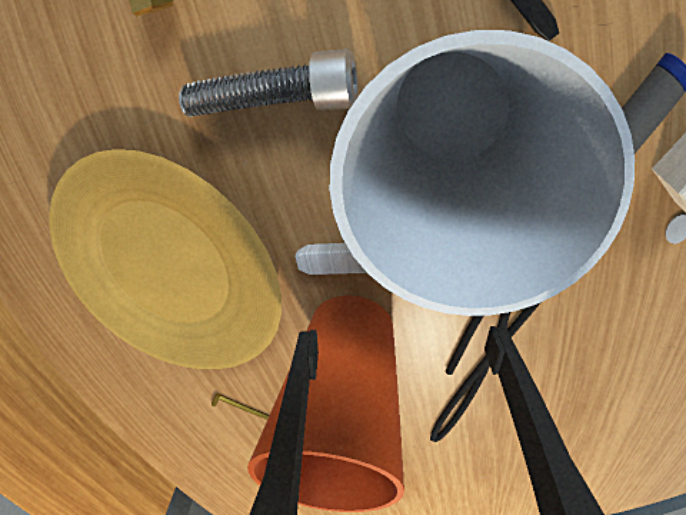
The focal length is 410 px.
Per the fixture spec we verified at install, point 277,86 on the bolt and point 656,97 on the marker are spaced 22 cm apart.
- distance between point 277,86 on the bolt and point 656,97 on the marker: 22 cm
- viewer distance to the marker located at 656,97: 17.3 cm
